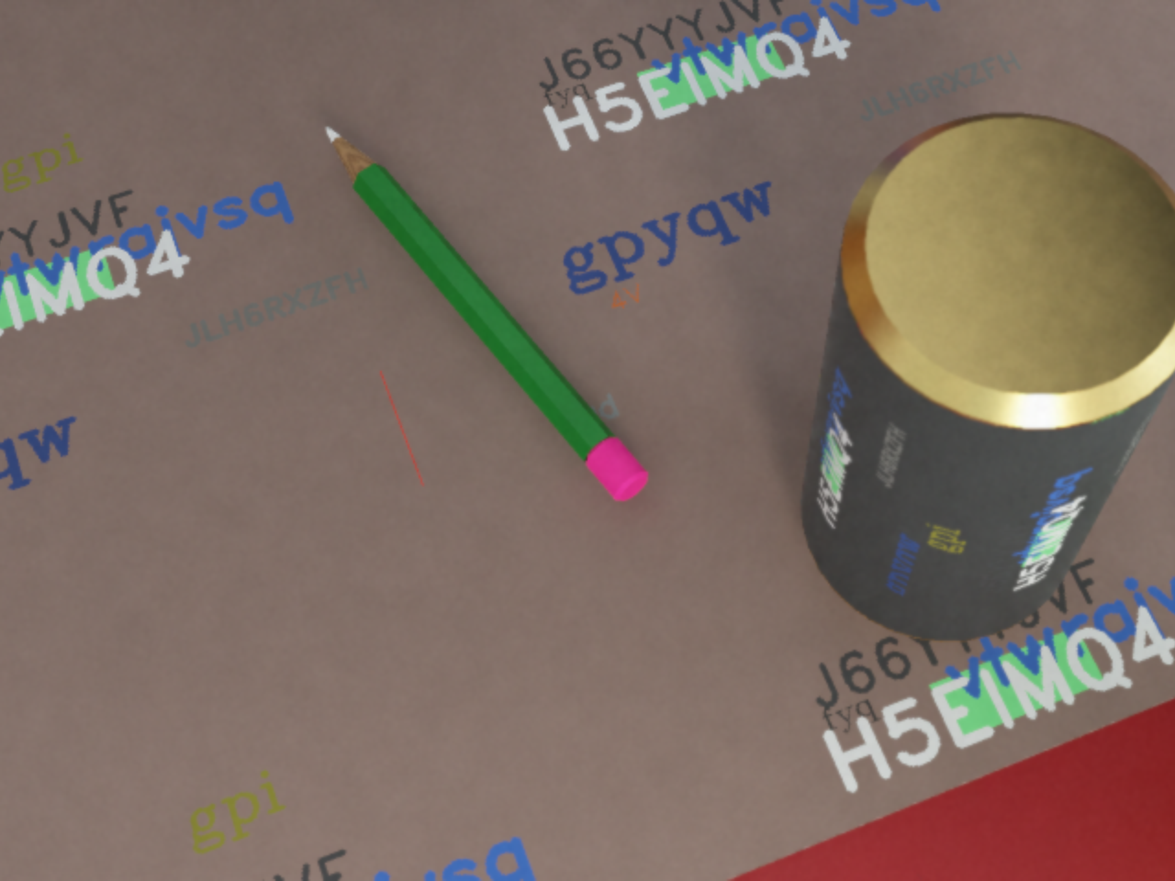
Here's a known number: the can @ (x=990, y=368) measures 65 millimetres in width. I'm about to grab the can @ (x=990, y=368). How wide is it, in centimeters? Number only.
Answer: 6.5
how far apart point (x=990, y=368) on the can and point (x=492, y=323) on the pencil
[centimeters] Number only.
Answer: 16.5
